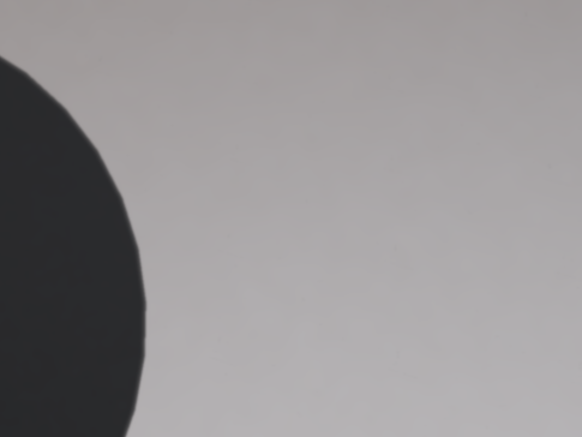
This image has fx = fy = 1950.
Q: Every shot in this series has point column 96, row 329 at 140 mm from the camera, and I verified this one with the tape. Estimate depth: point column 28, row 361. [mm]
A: about 138 mm
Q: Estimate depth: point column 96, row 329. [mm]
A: 140 mm
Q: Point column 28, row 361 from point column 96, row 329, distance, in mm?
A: about 6 mm
